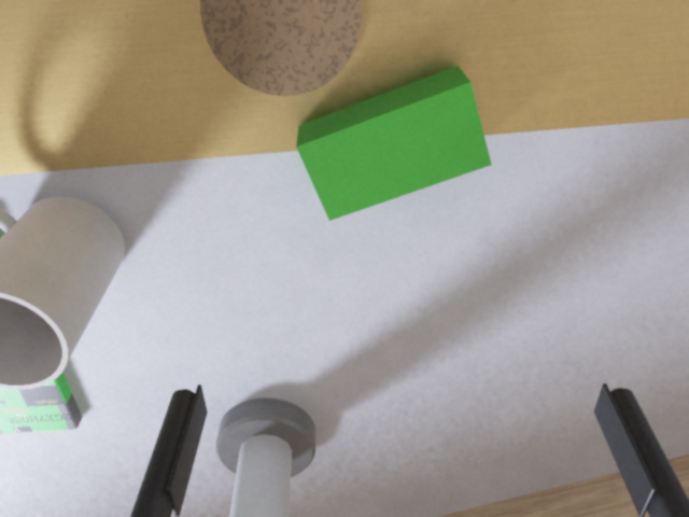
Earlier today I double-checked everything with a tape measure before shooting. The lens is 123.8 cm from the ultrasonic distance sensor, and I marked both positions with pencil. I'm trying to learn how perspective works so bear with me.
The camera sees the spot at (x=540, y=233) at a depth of 42.7 cm.
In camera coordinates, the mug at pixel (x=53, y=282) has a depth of 33 cm.
